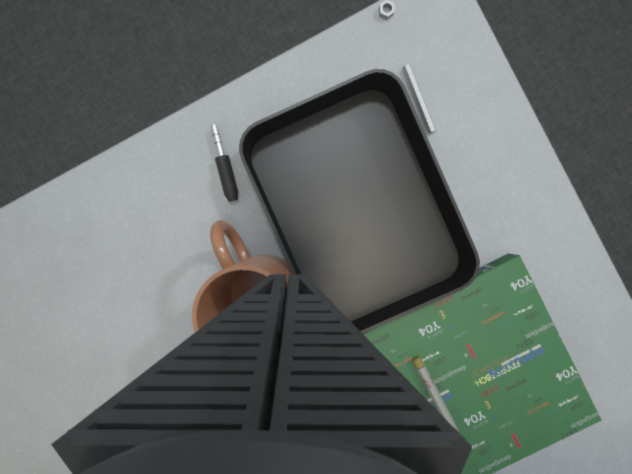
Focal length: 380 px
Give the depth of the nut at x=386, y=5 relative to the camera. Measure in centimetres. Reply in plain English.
Its depth is about 34.6 cm.

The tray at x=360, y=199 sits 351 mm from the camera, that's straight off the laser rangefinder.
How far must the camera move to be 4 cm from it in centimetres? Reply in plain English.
That would be 31.1 cm.

